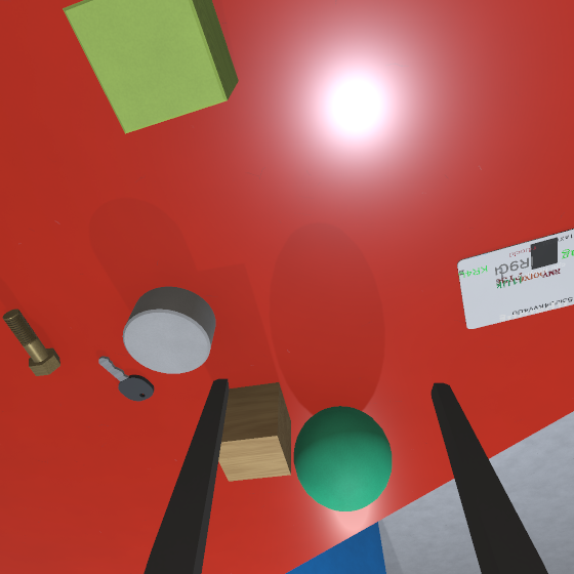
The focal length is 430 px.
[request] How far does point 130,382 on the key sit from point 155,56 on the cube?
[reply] ~219 millimetres
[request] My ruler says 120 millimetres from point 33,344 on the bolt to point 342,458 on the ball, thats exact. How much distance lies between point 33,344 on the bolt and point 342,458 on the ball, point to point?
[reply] 120 millimetres
